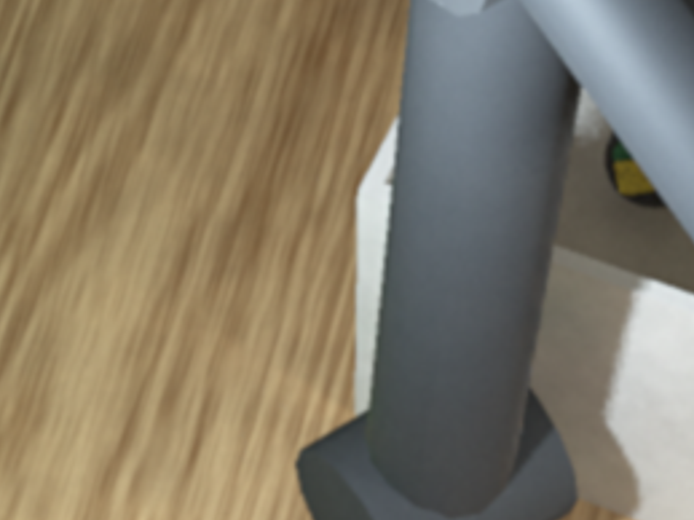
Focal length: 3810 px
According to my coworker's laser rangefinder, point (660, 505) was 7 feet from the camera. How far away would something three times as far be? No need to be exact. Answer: That comes to 21 feet.
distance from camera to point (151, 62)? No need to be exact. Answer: The camera is 8 feet from point (151, 62).
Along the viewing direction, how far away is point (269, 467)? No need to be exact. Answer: It's 7 feet away.
